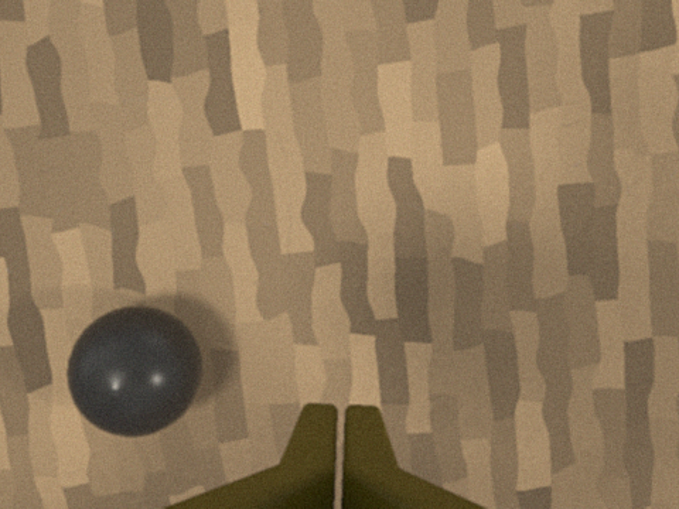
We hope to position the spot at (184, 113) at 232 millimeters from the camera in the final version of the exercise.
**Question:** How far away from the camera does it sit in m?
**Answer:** Roughly 0.227 m from the viewpoint.

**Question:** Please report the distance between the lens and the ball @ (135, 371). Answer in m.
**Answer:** 0.2 m, roughly.

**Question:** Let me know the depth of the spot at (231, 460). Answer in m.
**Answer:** About 0.244 m from the camera.

